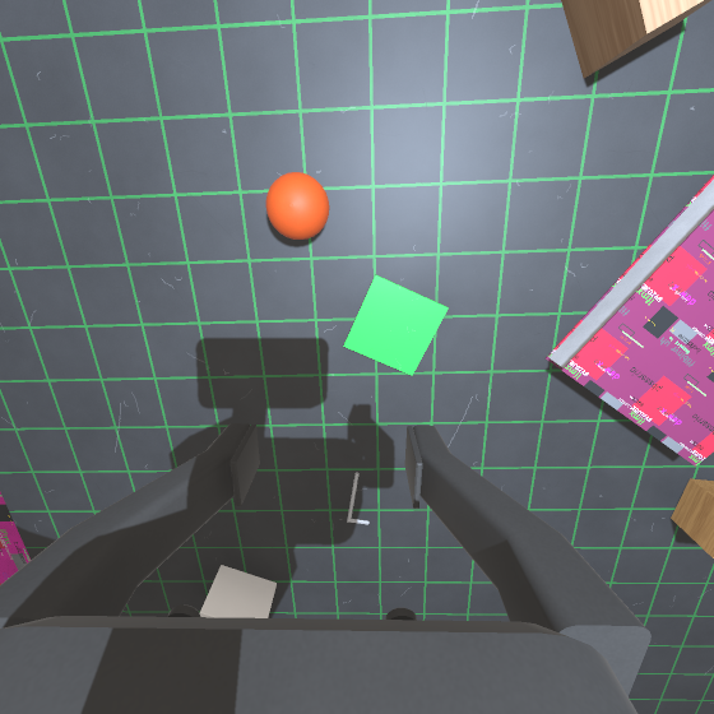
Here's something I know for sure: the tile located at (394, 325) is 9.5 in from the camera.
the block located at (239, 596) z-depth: 12 in
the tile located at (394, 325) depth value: 9.5 in
